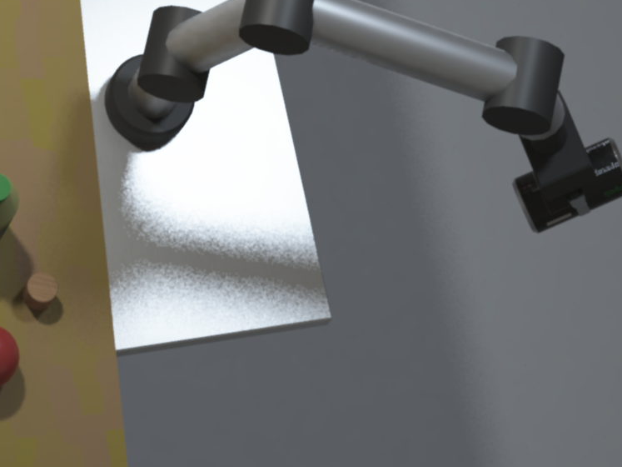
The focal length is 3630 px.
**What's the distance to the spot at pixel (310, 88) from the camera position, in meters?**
The depth of the spot at pixel (310, 88) is 4.98 meters.

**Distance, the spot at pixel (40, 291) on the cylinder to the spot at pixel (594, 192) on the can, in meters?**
The distance from the spot at pixel (40, 291) on the cylinder to the spot at pixel (594, 192) on the can is 0.61 meters.

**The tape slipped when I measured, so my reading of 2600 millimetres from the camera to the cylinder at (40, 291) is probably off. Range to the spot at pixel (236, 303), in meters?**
The depth of the spot at pixel (236, 303) is 3.99 meters.

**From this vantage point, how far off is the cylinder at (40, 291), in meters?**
The depth at the cylinder at (40, 291) is 3.9 meters.

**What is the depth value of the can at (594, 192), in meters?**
The camera sees the can at (594, 192) at a depth of 3.97 meters.

